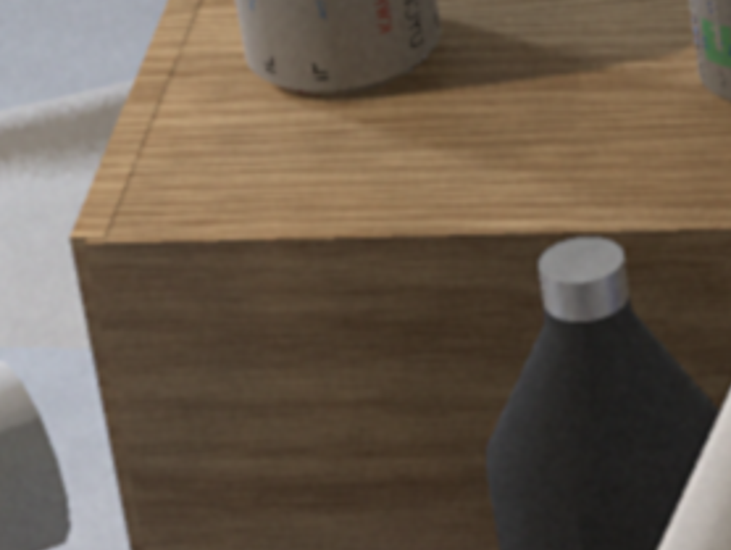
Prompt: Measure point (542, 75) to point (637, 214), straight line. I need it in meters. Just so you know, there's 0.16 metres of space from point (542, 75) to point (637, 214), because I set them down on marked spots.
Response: 0.16

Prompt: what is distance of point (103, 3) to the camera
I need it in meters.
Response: 6.43

